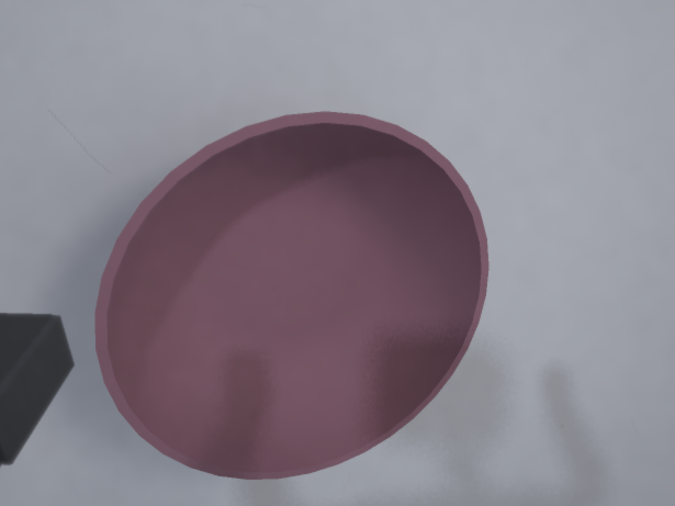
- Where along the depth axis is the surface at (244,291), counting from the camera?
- 18.8 cm
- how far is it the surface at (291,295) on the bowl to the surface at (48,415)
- 9.2 cm
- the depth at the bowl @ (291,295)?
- 19.6 cm
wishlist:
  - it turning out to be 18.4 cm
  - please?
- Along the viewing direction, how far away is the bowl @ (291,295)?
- 19.6 cm
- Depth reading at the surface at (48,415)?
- 18.4 cm
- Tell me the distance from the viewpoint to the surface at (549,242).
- 23.7 cm
